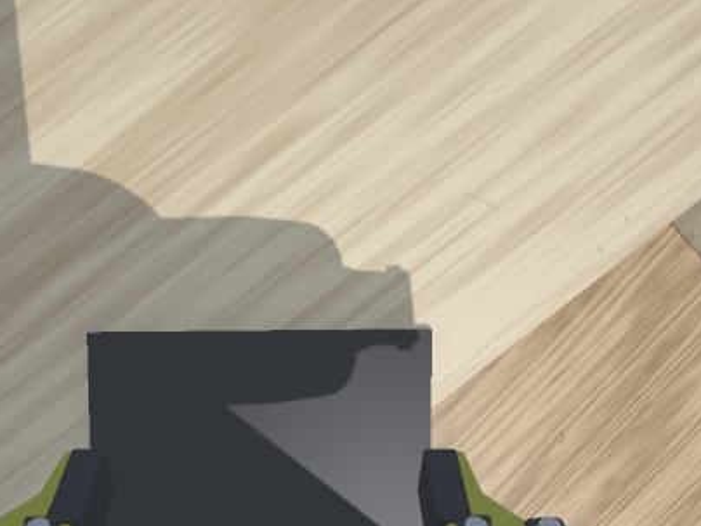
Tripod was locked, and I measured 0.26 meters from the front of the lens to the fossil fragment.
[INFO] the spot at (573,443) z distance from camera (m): 0.22
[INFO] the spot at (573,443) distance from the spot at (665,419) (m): 0.03
